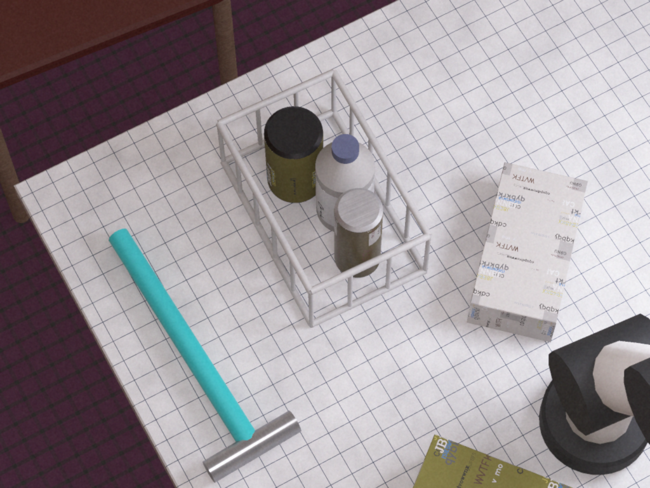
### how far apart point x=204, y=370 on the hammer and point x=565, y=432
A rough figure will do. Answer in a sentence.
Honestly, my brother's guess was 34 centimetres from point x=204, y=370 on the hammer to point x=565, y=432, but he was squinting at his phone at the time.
The direct distance between point x=204, y=370 on the hammer and point x=565, y=432 works out to 40 centimetres.

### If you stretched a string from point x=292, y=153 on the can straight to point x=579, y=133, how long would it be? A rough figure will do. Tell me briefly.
Point x=292, y=153 on the can and point x=579, y=133 are 37 centimetres apart.

